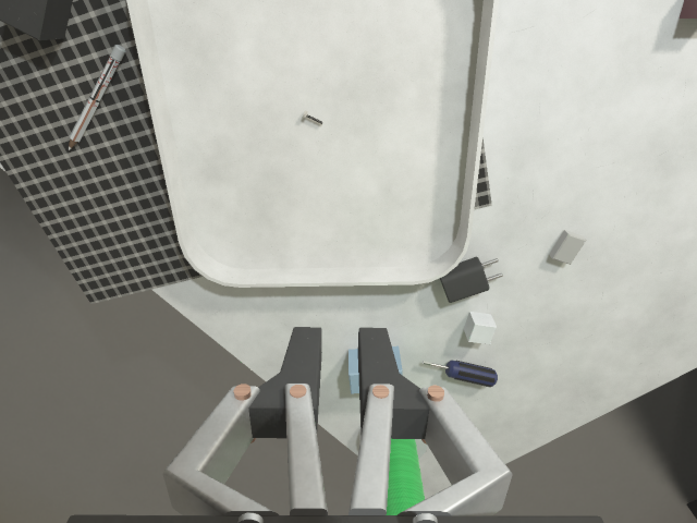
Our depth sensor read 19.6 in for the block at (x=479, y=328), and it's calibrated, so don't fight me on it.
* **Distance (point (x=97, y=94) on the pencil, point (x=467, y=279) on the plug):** 15.1 in
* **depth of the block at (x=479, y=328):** 19.6 in
